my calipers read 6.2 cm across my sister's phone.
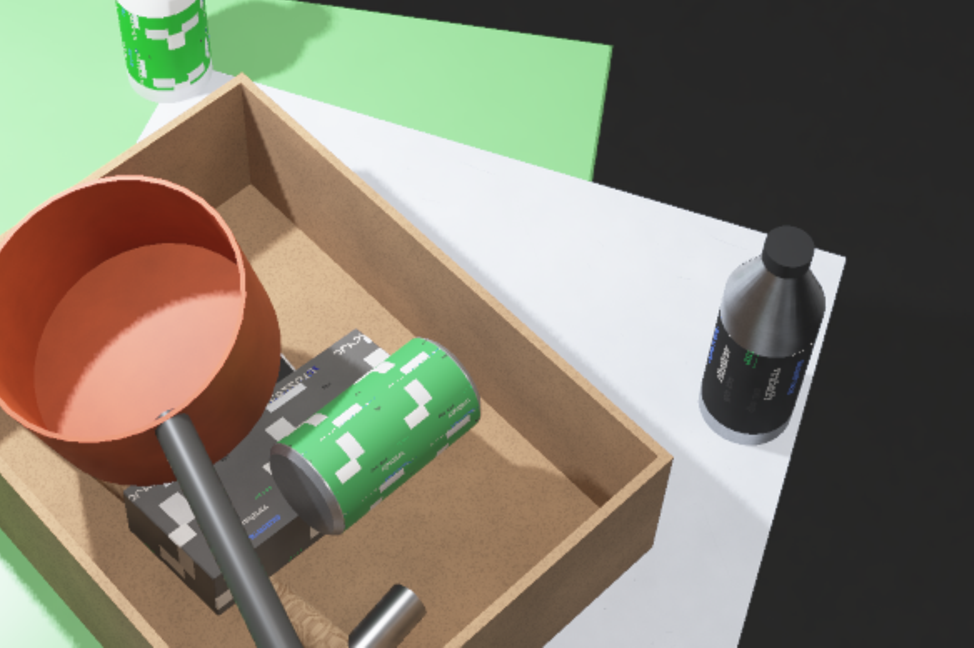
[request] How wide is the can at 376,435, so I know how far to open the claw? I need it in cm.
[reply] 6.4
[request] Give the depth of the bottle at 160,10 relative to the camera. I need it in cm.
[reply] 139
